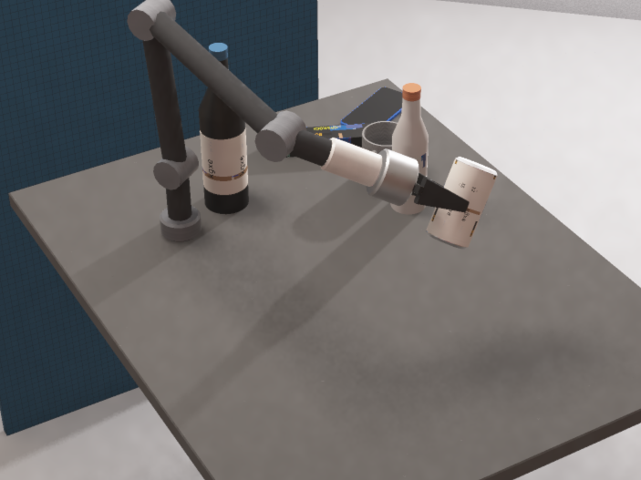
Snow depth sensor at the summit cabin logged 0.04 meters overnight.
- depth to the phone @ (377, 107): 2.8 meters
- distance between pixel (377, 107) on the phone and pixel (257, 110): 0.72 meters
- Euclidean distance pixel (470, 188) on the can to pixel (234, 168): 0.5 meters
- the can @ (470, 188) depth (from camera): 2.14 meters
